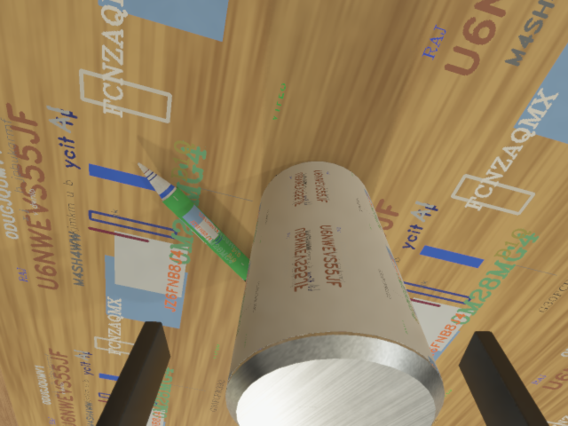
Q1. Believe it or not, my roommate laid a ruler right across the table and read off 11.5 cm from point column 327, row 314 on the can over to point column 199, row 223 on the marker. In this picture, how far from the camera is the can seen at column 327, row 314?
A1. approximately 8.3 cm

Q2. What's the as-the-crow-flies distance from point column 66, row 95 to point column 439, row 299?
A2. approximately 24.4 cm

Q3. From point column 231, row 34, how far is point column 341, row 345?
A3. approximately 13 cm

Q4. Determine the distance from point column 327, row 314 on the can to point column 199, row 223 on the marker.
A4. 11.5 cm

